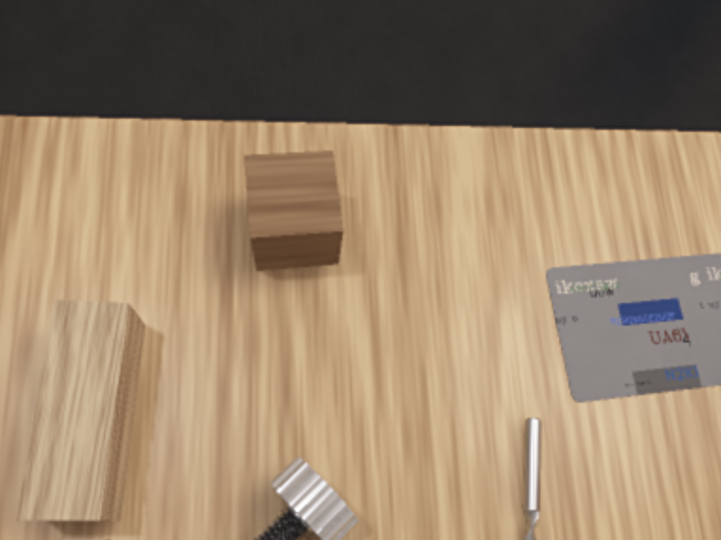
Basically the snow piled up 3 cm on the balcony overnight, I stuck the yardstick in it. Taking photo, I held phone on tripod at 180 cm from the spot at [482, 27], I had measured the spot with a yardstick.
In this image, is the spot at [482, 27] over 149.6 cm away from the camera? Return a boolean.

True

